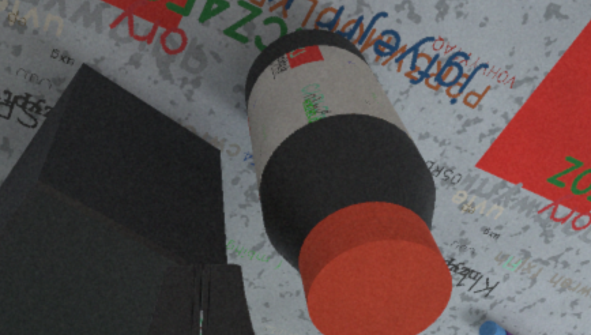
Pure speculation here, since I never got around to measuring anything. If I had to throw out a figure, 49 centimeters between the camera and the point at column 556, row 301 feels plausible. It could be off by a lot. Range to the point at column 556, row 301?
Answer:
~29 centimeters
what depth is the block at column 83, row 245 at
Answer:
~15 centimeters
